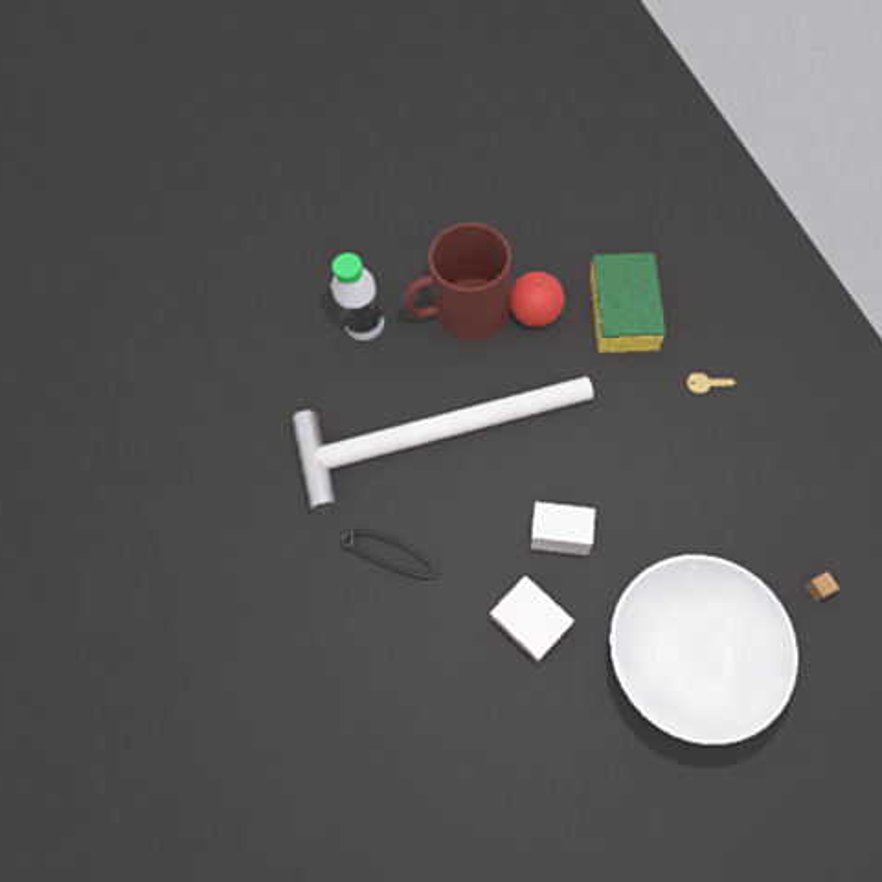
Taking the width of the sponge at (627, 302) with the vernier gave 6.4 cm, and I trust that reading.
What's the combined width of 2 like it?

That would be 12.8 cm.

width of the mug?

8.4 cm wide.

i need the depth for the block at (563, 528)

The camera is 65.1 cm from the block at (563, 528).

